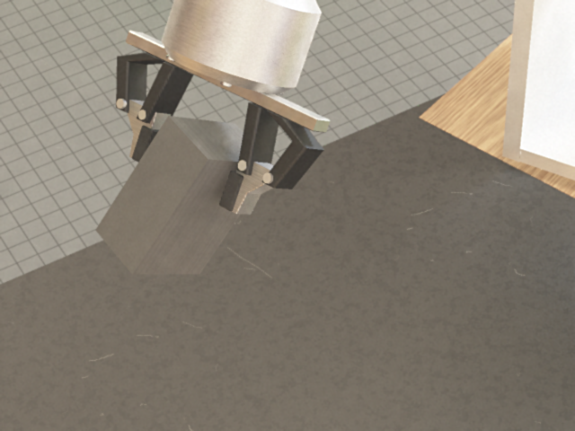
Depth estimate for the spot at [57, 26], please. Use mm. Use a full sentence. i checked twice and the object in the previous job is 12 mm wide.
Along the camera's viewing axis, the spot at [57, 26] is 2453 mm out.
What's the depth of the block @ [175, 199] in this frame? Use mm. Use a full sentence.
The range from the camera to the block @ [175, 199] is 712 mm.
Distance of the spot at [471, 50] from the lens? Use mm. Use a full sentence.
Seen from the camera, the spot at [471, 50] lies at a depth of 2380 mm.
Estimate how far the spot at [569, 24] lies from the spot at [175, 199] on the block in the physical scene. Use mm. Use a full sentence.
In the real scene, the spot at [175, 199] on the block and the spot at [569, 24] are separated by 596 mm, point to point.
